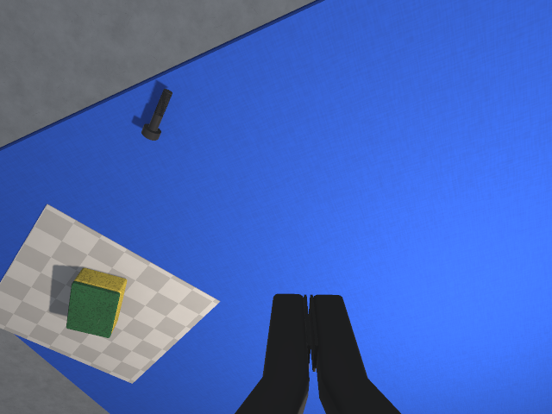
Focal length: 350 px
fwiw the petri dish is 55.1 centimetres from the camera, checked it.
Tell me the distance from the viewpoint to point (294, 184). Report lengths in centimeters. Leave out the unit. 42.9
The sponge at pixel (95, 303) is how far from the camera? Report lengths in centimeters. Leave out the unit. 48.5
